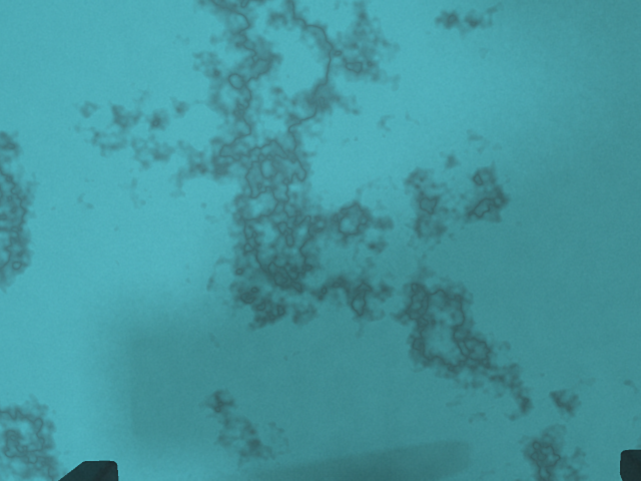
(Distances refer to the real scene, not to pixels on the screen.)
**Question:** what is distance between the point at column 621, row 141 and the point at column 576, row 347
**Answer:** approx. 4.3 cm

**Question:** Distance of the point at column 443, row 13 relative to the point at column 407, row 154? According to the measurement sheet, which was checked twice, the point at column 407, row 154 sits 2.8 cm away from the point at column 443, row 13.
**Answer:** 2.8 cm

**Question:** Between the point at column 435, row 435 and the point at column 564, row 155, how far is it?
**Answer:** approx. 6.4 cm

